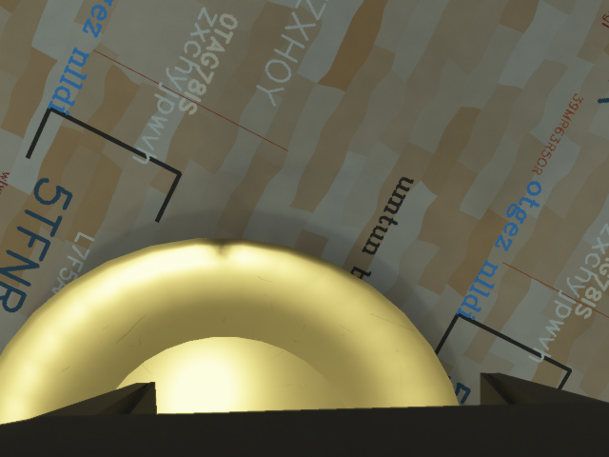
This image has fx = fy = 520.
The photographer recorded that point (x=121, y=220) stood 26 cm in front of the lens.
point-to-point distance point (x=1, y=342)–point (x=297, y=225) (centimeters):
16.3
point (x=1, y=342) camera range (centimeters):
26.6
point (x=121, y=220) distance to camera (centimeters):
26
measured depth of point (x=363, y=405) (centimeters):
26.7
